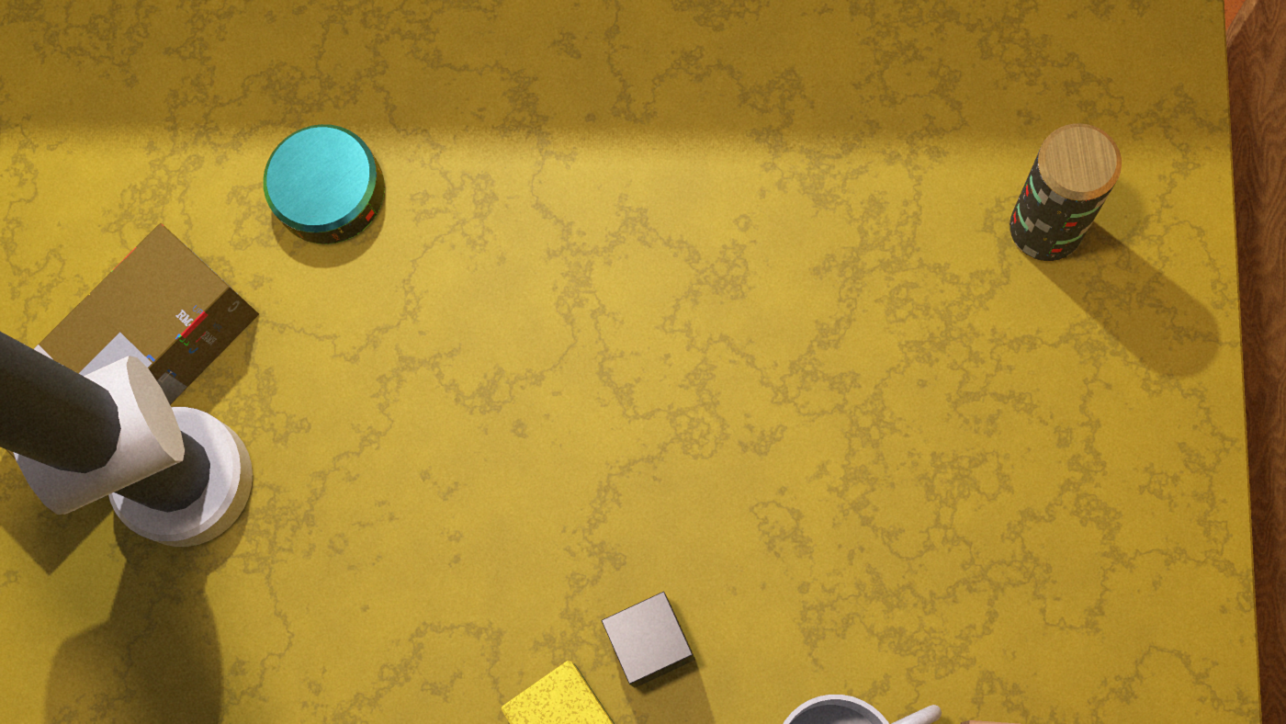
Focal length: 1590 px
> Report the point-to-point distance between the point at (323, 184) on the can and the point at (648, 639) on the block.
My estimate is 16.1 inches.
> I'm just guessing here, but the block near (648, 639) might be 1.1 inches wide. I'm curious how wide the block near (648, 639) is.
I'd estimate 1.8 inches.
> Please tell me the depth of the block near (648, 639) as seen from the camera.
Approximately 41.5 inches.
